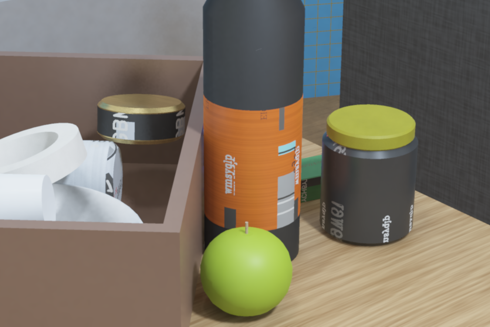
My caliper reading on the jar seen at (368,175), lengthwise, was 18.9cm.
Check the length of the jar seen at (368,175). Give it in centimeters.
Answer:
18.9cm
